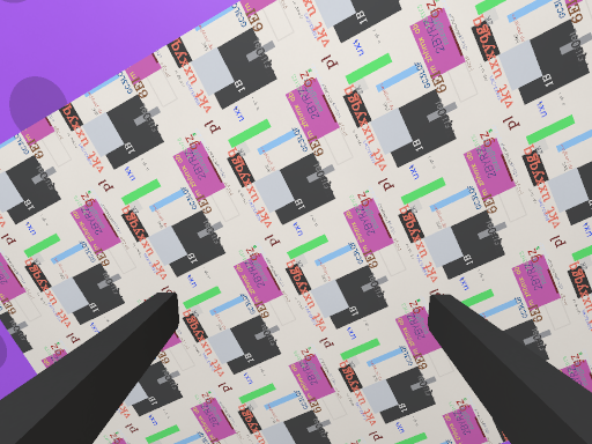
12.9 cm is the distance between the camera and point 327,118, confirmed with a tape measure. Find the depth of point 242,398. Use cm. 15.3 cm
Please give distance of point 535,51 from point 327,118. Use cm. 8.4 cm
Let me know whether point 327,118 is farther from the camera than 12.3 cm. yes
